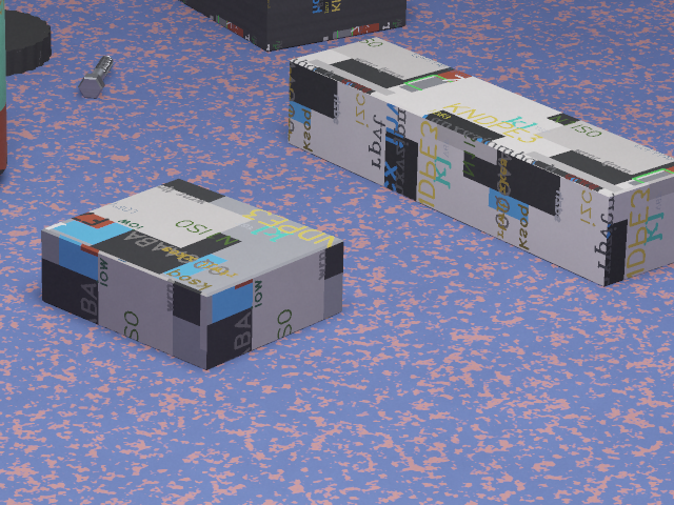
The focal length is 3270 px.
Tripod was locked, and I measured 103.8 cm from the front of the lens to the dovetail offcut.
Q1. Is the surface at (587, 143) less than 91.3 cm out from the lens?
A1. no

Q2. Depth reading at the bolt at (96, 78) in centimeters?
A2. 136.5

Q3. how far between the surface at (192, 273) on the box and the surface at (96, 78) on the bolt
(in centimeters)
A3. 25.3

